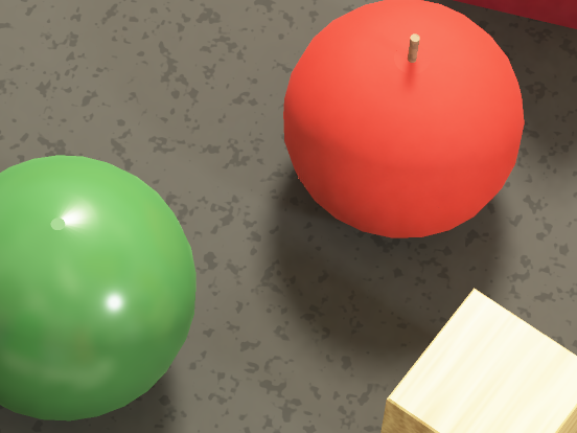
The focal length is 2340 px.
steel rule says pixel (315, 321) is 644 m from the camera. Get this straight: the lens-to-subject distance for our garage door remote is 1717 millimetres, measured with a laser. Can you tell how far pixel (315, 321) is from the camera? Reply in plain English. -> I think there's been a mix-up: it looks like 644 millimetres, not 644 m.
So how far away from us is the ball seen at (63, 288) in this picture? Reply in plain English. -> 573 millimetres, roughly.
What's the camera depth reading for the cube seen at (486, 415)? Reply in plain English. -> The cube seen at (486, 415) sits about 589 millimetres away.
